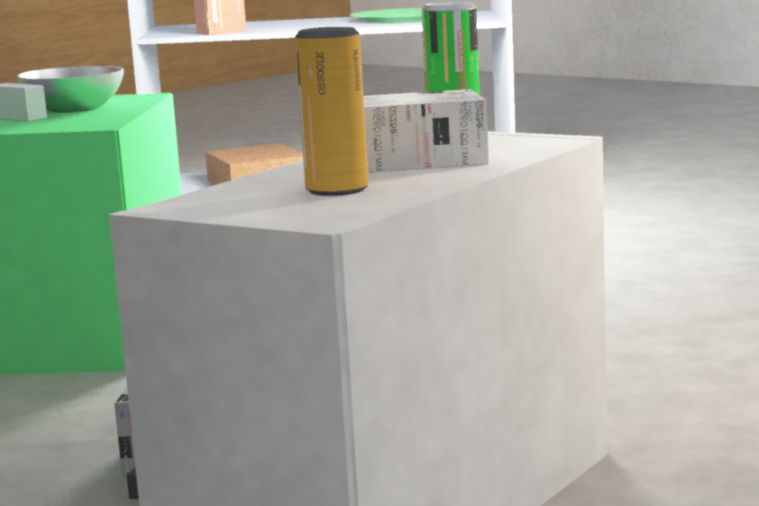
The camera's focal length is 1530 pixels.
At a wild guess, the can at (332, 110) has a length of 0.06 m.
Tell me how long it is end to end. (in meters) 0.14
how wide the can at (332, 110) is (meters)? 0.05
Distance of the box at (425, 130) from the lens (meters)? 1.36
